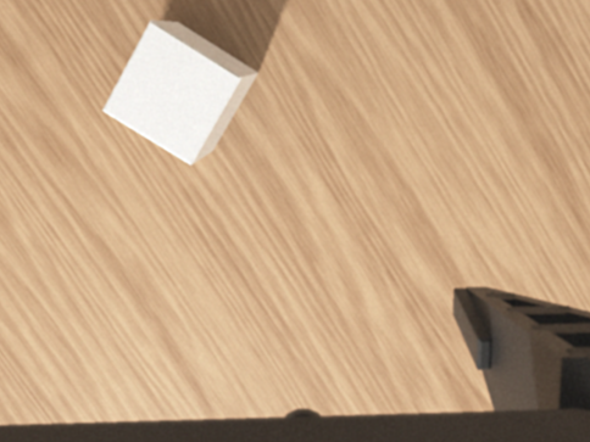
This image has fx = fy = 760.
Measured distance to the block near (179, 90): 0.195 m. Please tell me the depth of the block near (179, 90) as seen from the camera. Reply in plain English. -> It's 0.195 m.
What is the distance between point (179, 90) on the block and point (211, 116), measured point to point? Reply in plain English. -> Straight line: 0.01 m.
